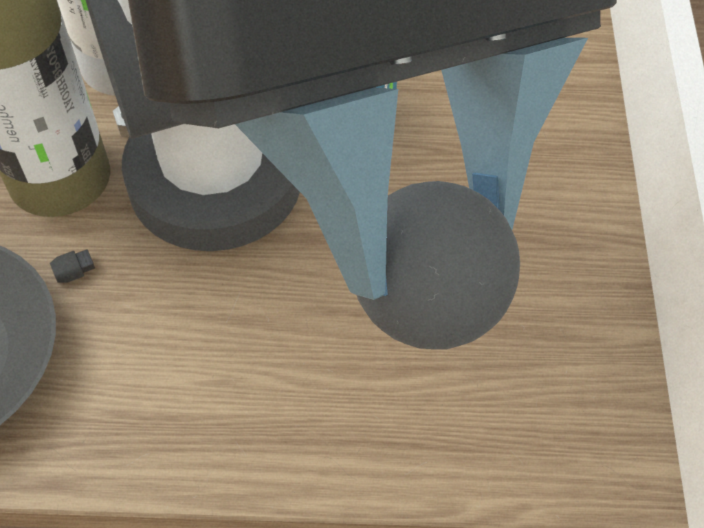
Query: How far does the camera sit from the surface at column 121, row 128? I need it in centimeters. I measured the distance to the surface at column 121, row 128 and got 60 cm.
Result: 60 cm
